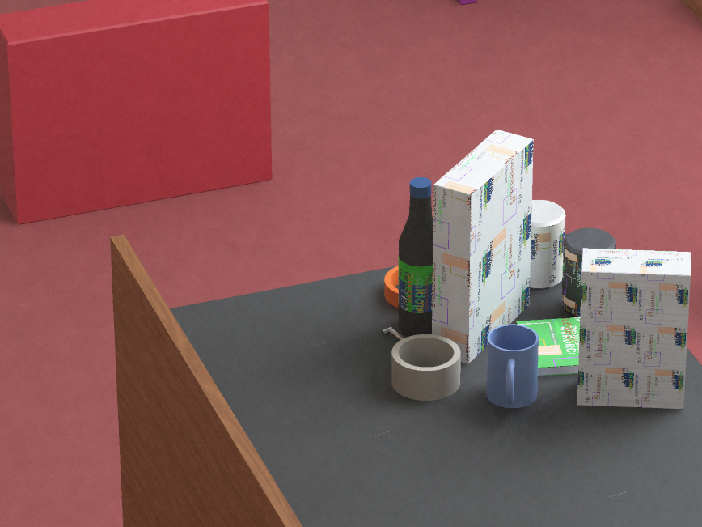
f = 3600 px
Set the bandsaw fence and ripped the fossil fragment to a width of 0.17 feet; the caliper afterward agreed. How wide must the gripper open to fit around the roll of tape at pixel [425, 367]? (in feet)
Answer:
Roughly 0.3 feet.
